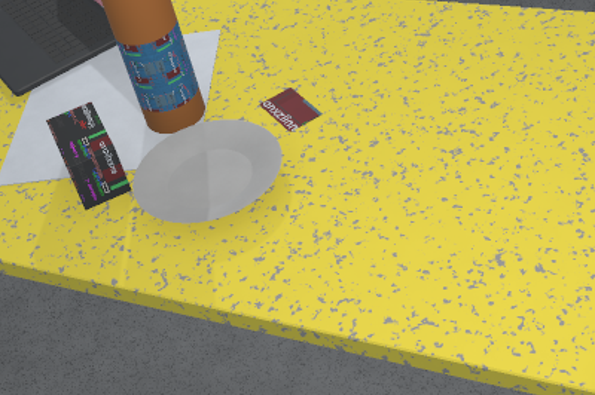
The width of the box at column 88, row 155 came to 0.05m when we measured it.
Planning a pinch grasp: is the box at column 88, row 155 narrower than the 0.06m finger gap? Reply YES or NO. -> YES
